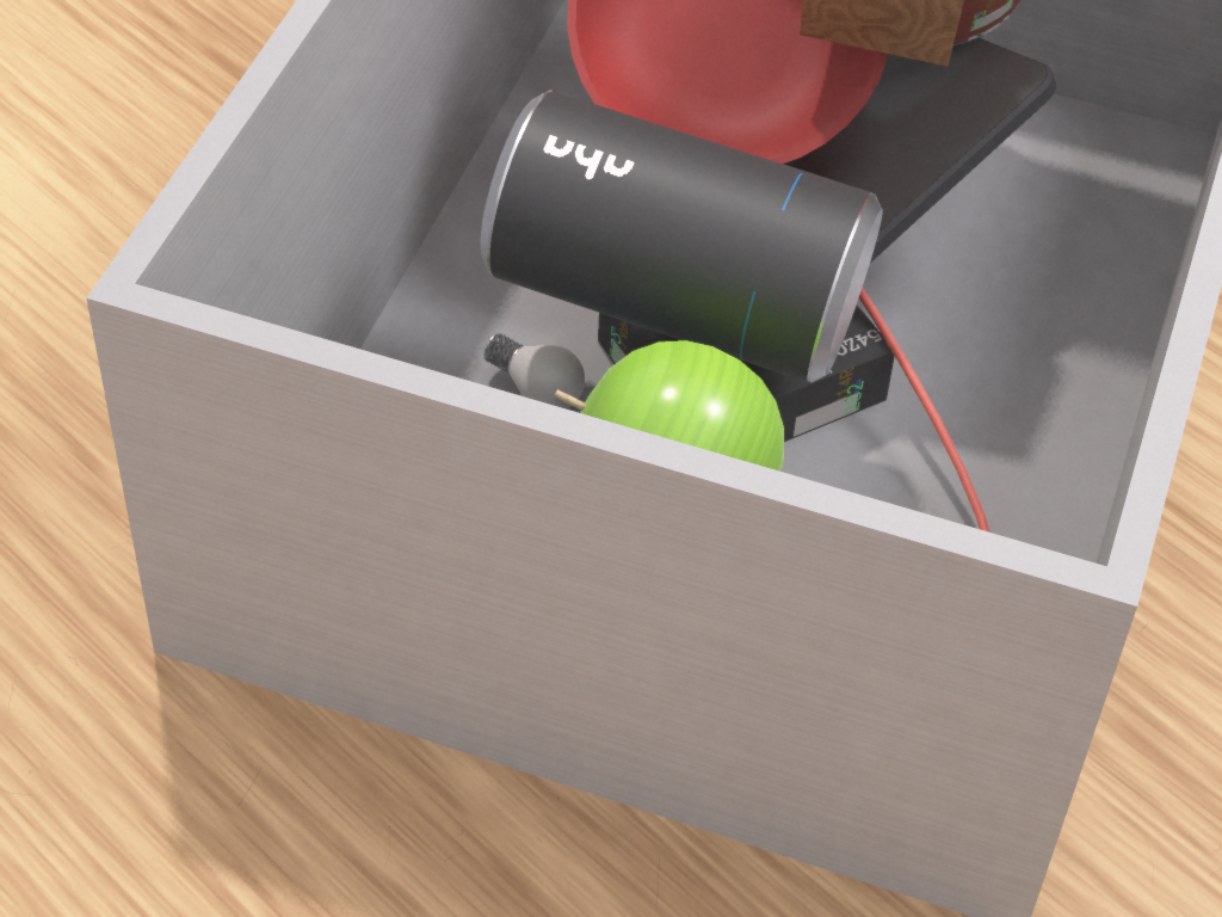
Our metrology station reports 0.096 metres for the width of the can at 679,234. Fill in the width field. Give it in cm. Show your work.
True size = 9.6 cm, as given
Answer: 9.6 cm
